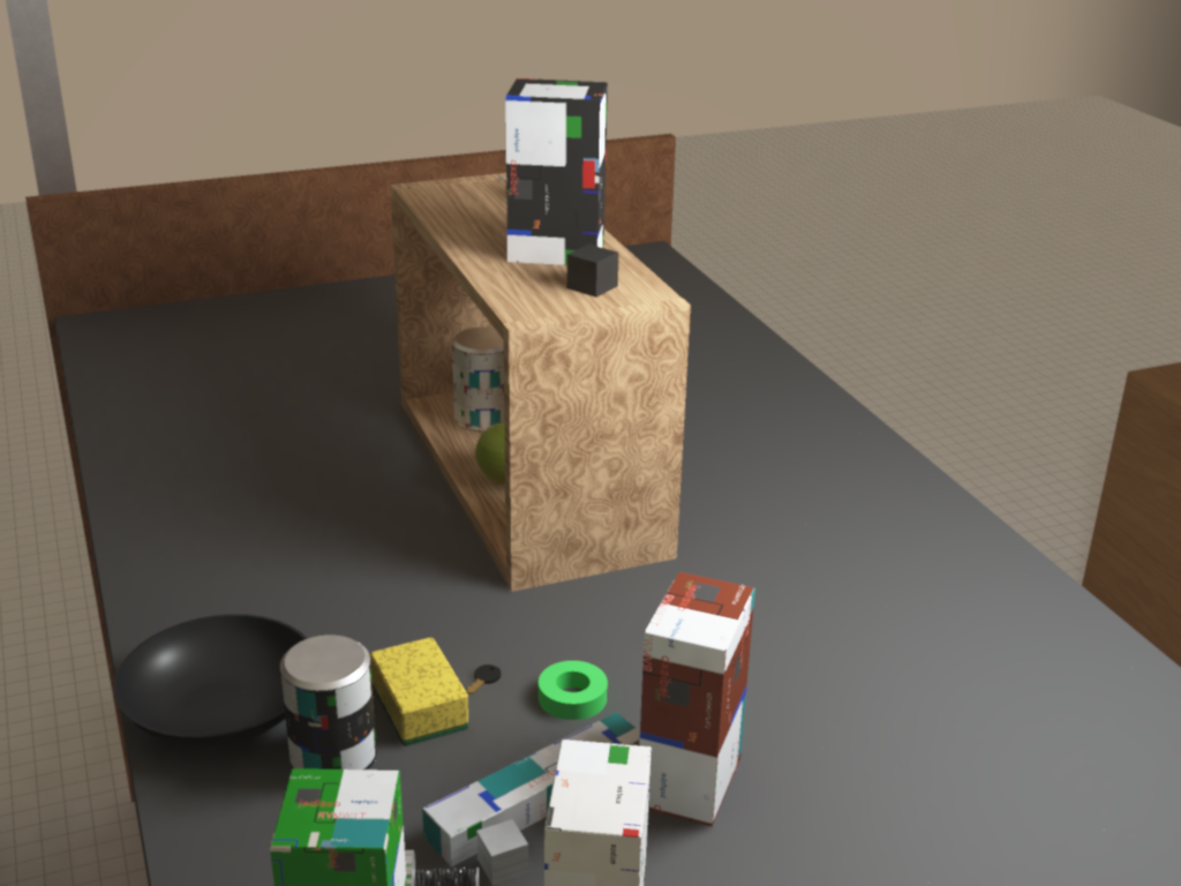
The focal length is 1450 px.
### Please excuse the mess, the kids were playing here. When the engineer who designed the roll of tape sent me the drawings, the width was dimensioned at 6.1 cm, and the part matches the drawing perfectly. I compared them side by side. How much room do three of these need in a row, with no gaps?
That would be 18.3 cm.

